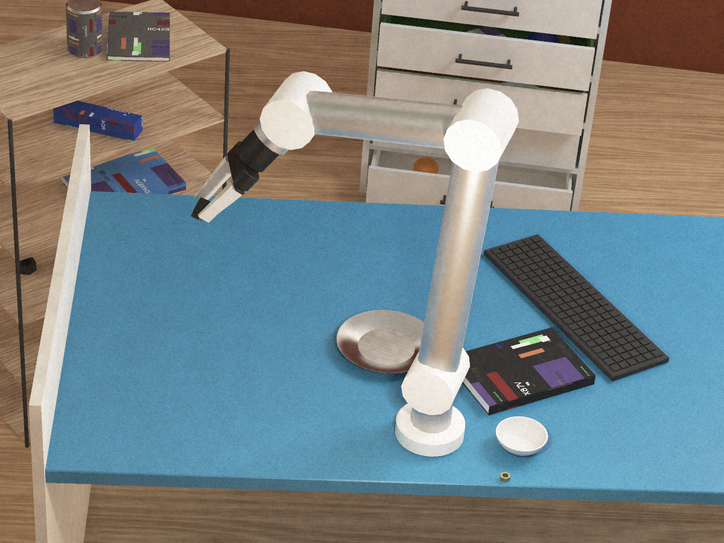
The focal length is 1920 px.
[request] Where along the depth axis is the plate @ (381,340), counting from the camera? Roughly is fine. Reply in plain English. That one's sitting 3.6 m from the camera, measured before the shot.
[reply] Depth: 3.6 m.
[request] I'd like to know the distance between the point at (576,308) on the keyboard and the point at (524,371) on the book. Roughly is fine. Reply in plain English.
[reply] Straight line: 0.2 m.
